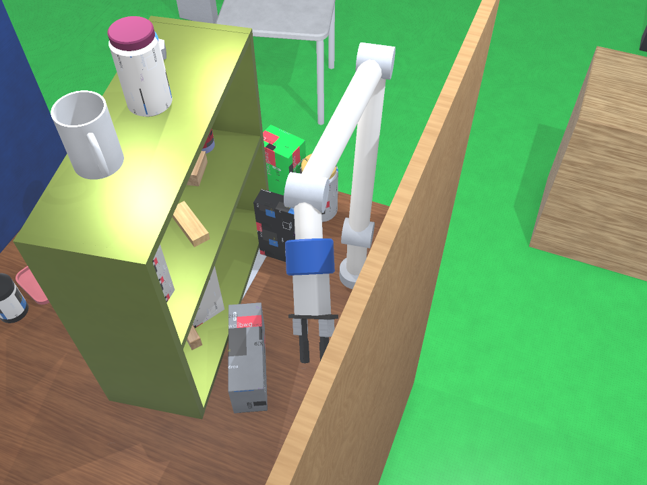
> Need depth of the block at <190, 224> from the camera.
The camera is 1.199 metres from the block at <190, 224>.
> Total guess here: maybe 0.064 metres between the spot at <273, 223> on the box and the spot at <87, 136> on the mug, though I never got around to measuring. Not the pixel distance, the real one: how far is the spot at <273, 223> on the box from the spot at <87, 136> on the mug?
Approximately 0.547 metres.
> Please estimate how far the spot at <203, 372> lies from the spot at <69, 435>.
I'd say 0.265 metres.
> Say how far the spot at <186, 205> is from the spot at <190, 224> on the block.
approx 0.047 metres
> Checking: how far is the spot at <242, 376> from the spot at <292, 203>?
0.383 metres or so.
